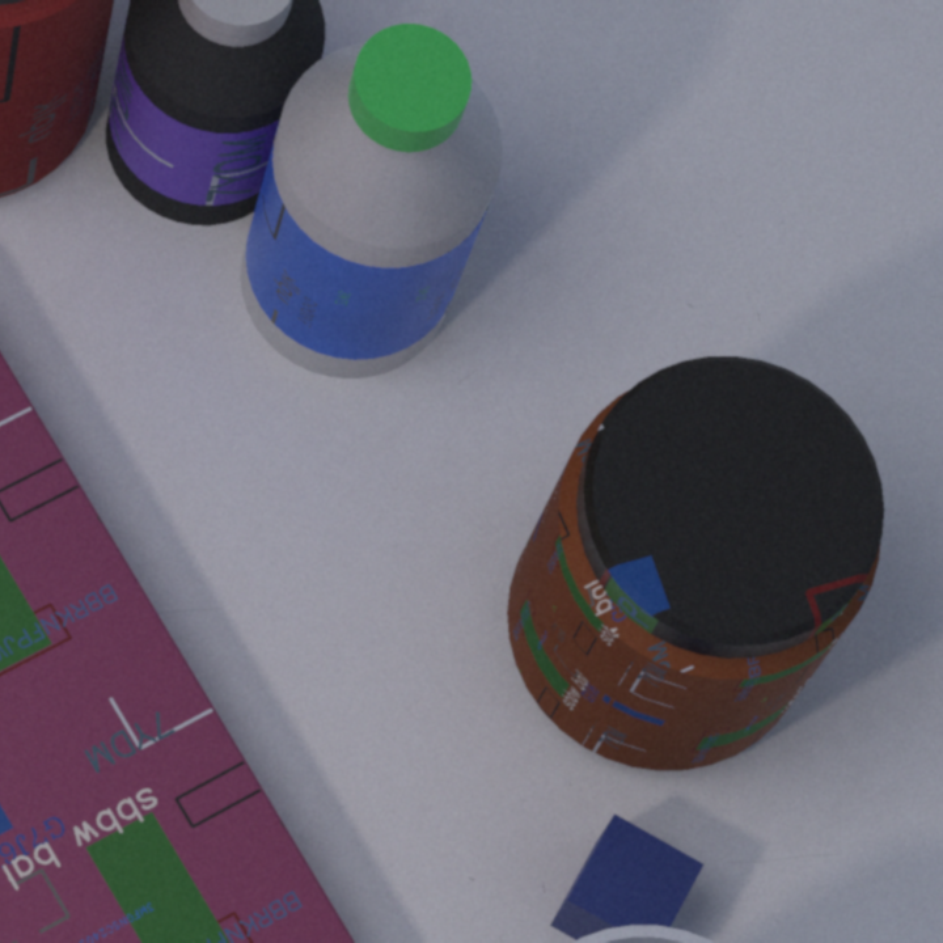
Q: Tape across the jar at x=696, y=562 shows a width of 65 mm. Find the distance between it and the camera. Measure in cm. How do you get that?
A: Physical size ≈ 6.5 cm, as given
Edges: (553, 492), (840, 636)
Size in the image = √((840 − 553)² + (636 − 492)²) = 321 px
Focal length ≈ 4740 px
Depth = focal length × physical size ÷ size in the image = 4740 × 6.5 ÷ 321 = 96.0 cm
